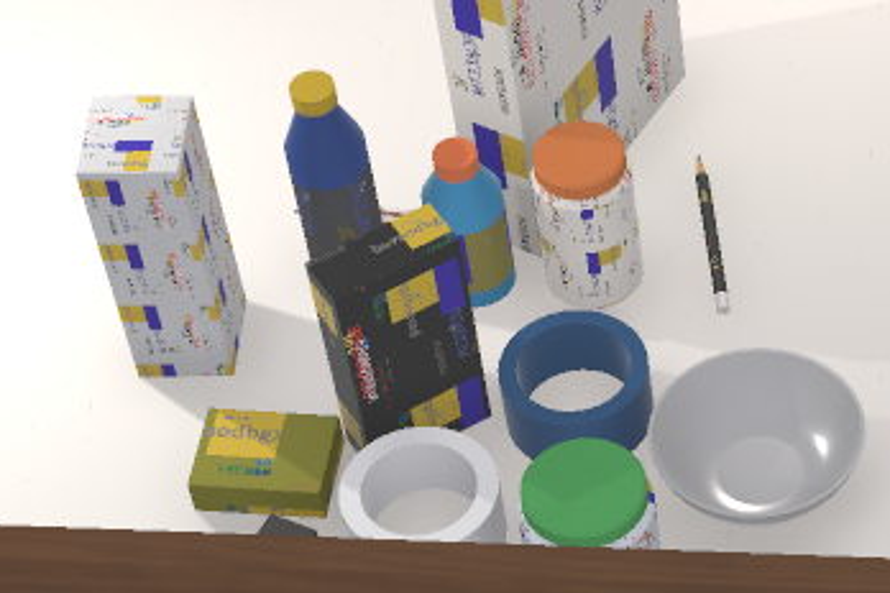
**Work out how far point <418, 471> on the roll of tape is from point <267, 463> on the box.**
0.1m.

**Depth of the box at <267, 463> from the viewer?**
2.19m.

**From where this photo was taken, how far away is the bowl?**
2.22m.

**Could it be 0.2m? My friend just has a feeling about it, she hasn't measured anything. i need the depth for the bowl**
2.22m.

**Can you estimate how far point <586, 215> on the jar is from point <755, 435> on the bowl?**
0.18m.

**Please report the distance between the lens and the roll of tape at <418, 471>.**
2.19m.

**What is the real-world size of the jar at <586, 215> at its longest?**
0.13m.

